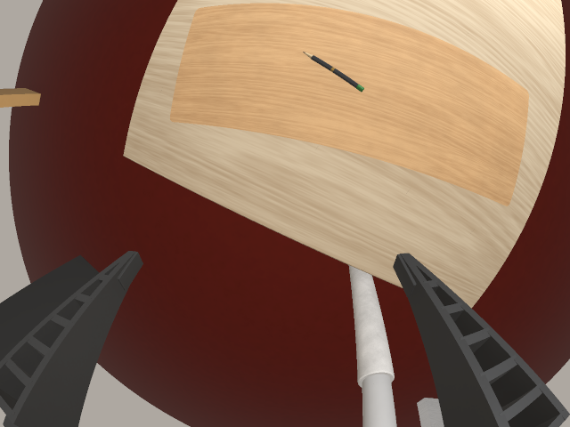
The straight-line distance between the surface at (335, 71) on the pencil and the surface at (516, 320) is 194 cm.
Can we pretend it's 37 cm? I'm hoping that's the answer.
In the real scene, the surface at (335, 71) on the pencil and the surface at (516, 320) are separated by 194 cm, point to point.
